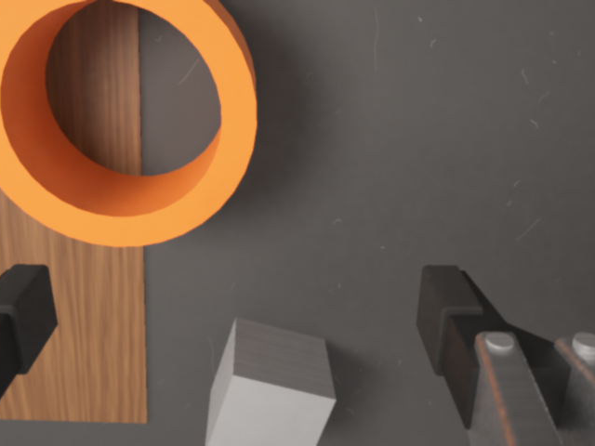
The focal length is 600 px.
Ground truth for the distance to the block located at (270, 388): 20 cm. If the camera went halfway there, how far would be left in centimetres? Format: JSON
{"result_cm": 10}
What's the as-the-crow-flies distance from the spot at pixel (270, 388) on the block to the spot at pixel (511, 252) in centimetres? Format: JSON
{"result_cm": 10.4}
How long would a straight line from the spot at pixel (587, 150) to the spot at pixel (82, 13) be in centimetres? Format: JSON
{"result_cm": 17.5}
